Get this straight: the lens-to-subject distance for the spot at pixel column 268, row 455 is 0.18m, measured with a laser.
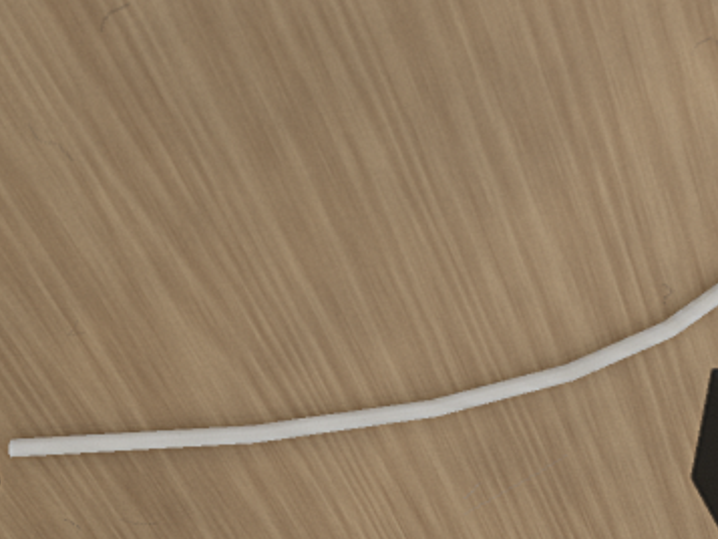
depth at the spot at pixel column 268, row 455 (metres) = 0.18
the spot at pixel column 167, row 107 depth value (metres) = 0.15
